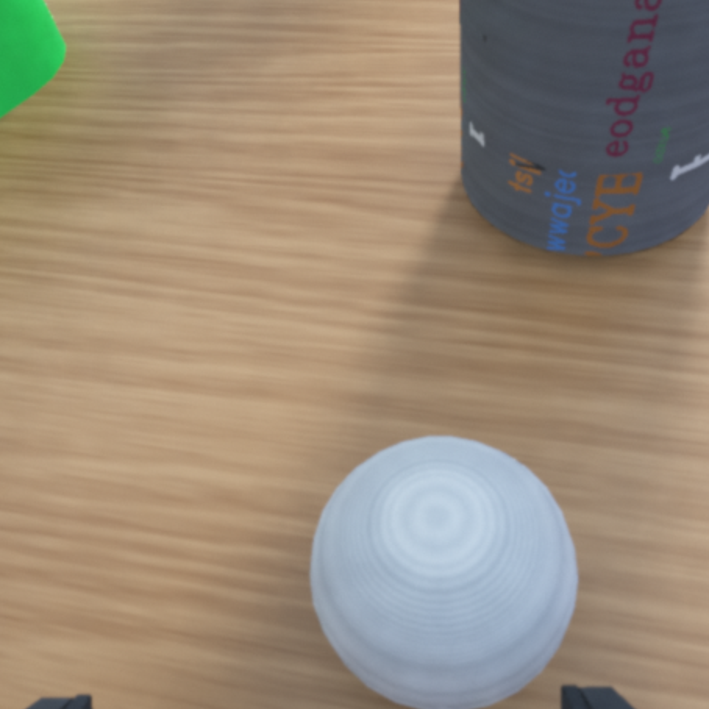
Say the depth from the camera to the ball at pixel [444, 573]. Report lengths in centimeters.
9.5
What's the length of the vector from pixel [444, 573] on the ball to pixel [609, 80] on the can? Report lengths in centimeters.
9.7
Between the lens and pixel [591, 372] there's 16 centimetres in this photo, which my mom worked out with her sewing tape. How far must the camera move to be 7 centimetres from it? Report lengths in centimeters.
9
